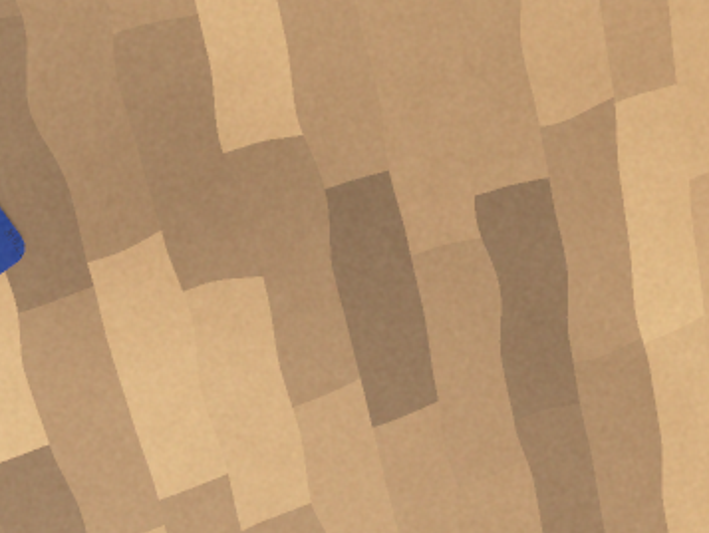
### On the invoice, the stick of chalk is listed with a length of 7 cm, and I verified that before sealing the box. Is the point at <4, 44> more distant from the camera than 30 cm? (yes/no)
no

